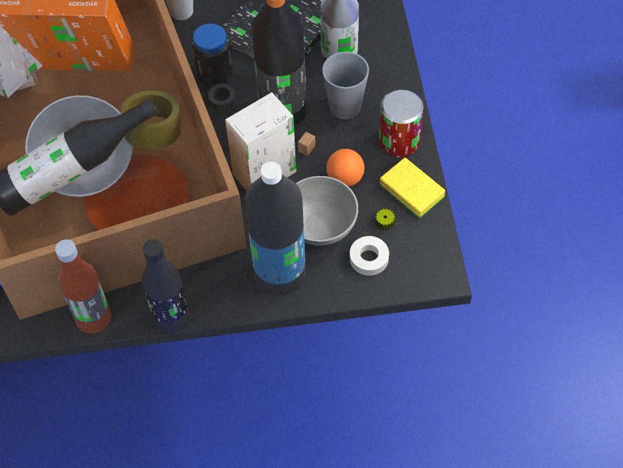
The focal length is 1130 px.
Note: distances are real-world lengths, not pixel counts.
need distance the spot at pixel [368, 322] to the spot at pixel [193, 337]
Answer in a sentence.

The vector from the spot at pixel [368, 322] to the spot at pixel [193, 337] has a length of 3 ft.

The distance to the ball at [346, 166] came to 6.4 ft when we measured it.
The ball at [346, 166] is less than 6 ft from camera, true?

no

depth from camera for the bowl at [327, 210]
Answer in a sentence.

Measured from the camera, the bowl at [327, 210] is 6.5 ft away.

